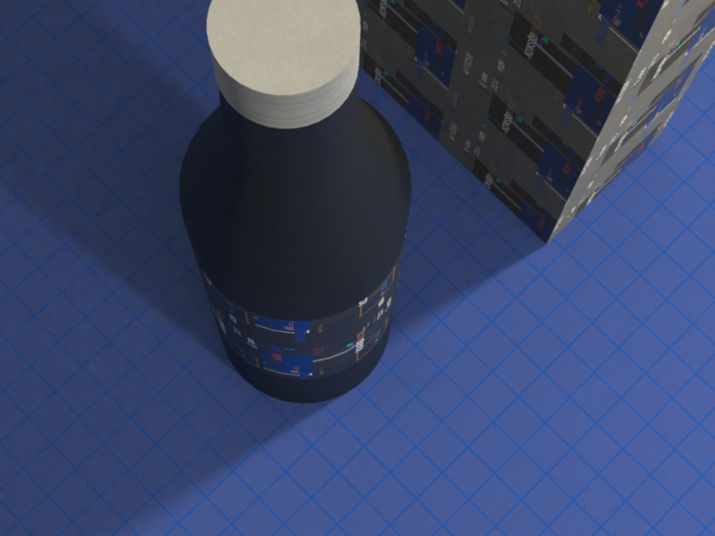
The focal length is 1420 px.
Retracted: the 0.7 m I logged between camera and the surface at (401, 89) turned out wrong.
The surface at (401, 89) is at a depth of 0.51 m.
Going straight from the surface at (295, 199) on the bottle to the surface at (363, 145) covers 0.02 m.
